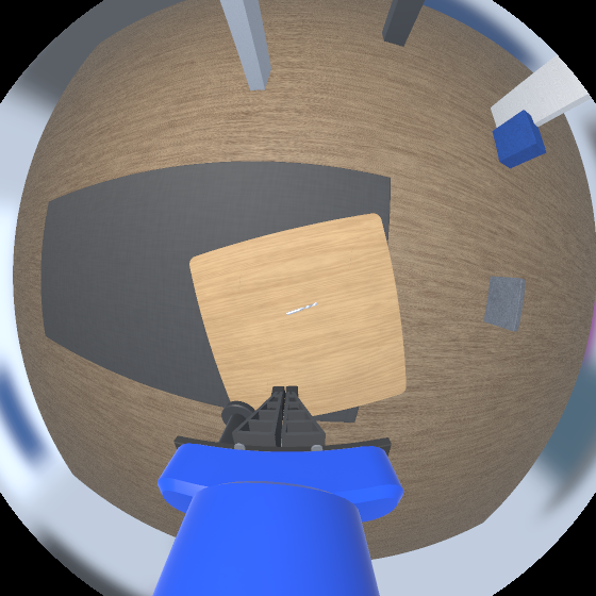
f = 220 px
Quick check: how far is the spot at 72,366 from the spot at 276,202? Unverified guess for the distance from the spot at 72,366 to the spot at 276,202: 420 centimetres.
260.5 centimetres
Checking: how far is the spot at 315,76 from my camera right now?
100.5 centimetres
